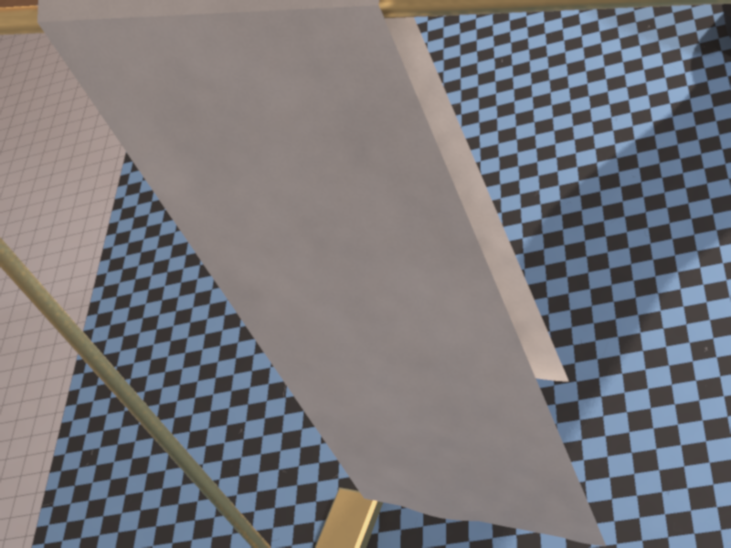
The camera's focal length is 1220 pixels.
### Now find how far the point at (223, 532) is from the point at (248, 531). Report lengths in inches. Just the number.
6

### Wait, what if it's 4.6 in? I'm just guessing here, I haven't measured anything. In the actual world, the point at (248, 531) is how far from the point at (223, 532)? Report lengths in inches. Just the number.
6

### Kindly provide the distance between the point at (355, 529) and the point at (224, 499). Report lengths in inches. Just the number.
5.6

